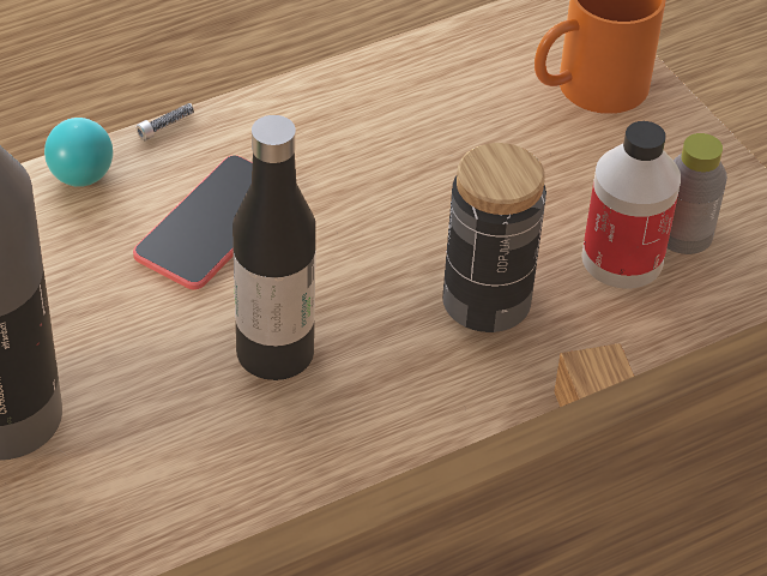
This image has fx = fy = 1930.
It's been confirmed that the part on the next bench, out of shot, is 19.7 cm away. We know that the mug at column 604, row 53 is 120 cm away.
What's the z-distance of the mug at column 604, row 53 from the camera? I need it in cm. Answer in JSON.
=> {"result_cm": 120}
